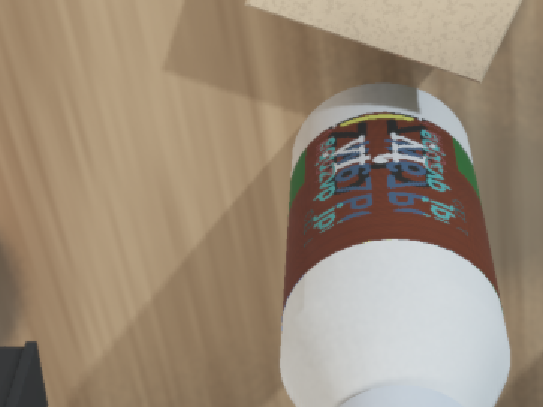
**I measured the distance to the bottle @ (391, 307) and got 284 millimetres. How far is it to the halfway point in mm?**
142 millimetres

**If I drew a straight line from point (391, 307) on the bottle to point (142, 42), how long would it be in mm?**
139 millimetres

